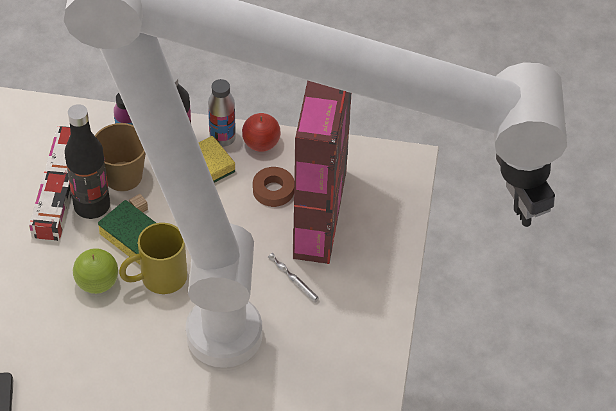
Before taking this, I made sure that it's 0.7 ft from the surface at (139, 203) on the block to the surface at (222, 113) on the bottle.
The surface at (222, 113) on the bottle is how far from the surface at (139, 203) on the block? 0.7 ft.
